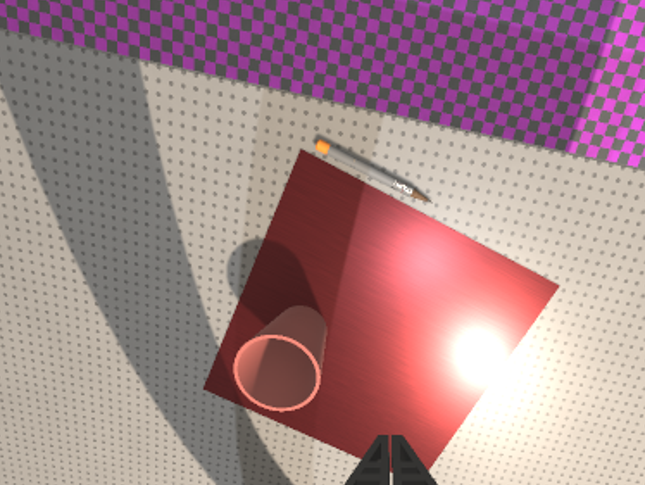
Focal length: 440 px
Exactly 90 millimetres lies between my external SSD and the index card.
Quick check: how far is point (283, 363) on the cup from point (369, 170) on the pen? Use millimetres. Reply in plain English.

187 mm

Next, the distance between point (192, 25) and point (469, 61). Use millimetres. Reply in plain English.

Looks like 674 mm.

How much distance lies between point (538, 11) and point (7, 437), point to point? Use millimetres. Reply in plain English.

Approximately 1241 mm.

